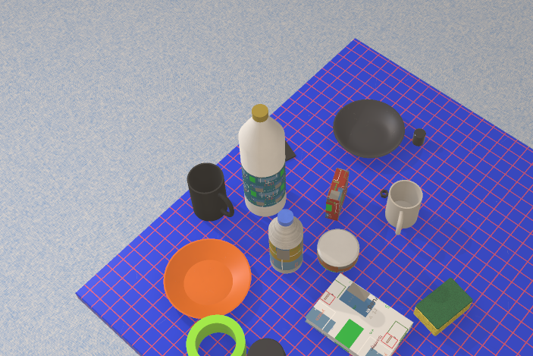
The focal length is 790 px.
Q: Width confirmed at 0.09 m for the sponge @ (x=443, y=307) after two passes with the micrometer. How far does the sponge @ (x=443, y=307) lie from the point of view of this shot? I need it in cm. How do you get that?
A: True size ≈ 9.0 cm (from the question)
Edge pixels: (431, 292), (454, 319)
Size in the image = √((454 - 431)² + (319 - 292)²) = 35 px
Depth = focal length · true size / size in the image = 790 · 9.0 / 35 = 203.1 cm
